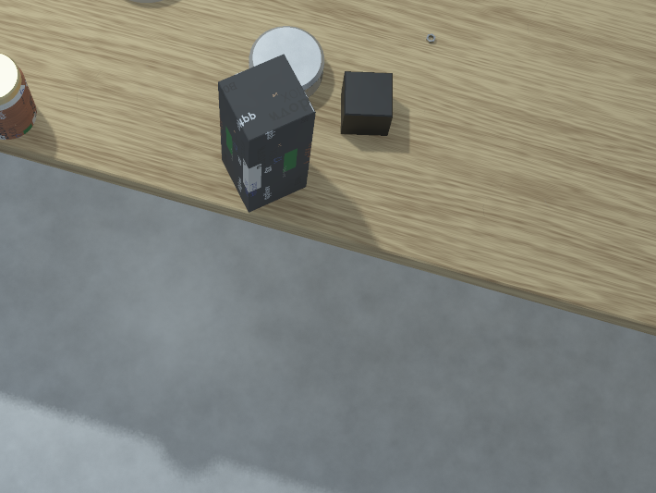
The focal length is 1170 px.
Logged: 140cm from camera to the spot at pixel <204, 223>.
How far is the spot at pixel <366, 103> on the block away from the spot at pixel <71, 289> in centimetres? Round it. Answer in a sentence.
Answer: The spot at pixel <366, 103> on the block and the spot at pixel <71, 289> are 57cm apart.
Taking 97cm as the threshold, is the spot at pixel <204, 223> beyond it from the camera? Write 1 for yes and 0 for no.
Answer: 1
